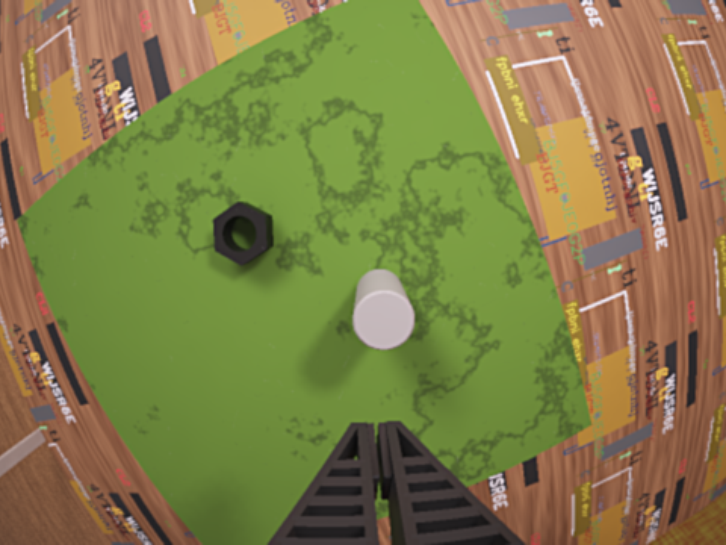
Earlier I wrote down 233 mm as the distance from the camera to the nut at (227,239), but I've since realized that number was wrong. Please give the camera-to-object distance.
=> around 267 mm
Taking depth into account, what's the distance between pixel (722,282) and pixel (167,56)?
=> around 550 mm
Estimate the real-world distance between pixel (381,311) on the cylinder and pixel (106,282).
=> around 241 mm
